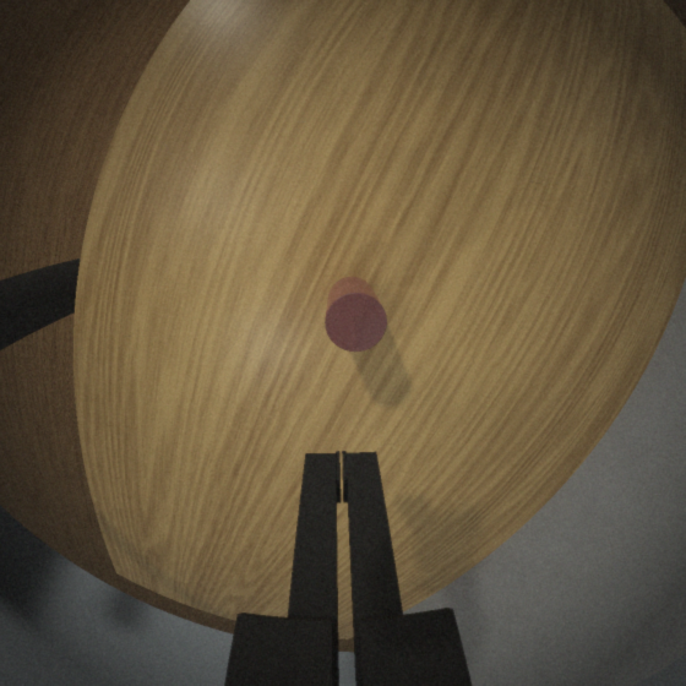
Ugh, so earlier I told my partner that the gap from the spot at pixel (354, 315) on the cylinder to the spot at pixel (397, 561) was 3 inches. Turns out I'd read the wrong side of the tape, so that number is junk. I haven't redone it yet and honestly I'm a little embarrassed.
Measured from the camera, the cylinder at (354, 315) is 6 inches away.
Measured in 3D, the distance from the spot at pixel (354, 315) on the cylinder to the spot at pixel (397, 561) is 15 inches.
